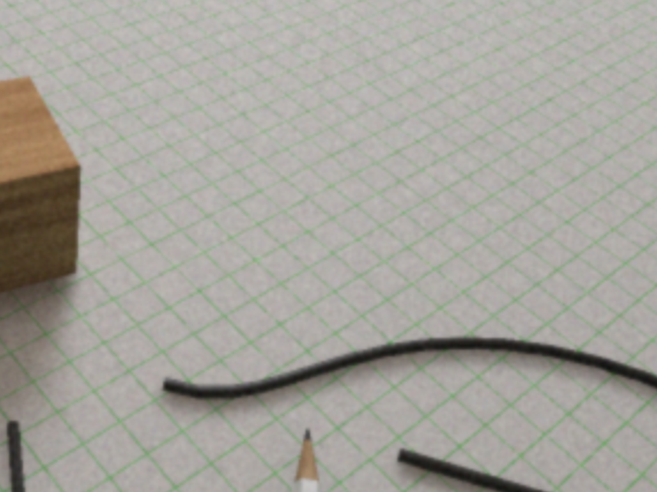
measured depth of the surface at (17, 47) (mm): 353
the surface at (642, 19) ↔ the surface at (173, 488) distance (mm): 364
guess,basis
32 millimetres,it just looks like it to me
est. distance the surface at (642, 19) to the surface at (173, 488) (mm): 364
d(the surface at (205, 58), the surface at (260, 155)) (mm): 65
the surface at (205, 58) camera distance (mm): 376
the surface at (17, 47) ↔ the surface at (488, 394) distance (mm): 230
